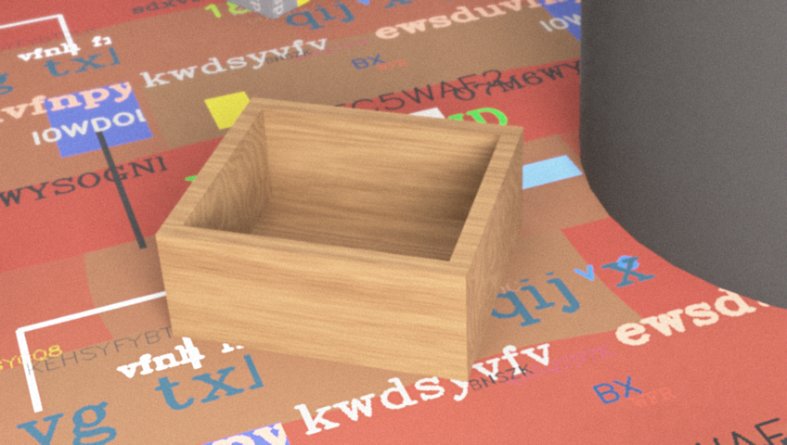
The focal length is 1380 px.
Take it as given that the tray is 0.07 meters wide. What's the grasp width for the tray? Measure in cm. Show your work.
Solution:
Actual size ≈ 7.0 cm (from the question)
So the width is 7.0 cm.
